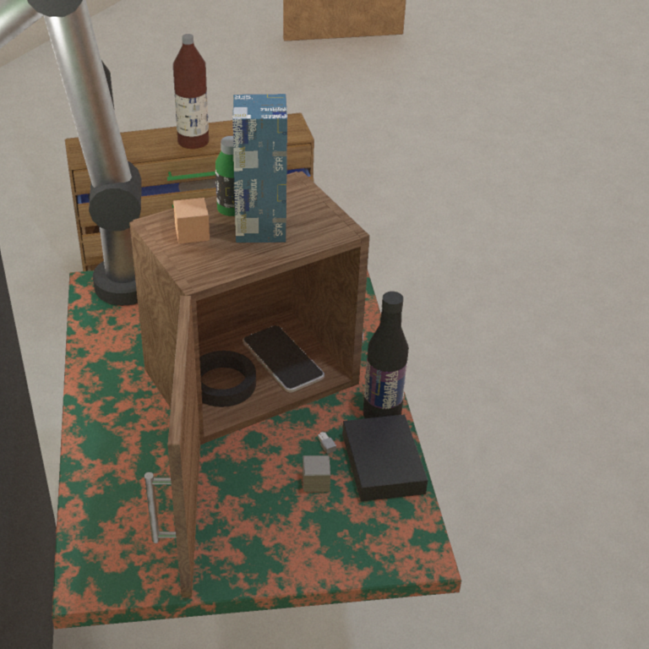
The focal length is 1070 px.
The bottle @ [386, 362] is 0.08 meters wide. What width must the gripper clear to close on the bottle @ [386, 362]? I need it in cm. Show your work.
Actual size ≈ 8.0 cm, as given
There's nothing to calculate: the width is 8.0 cm.
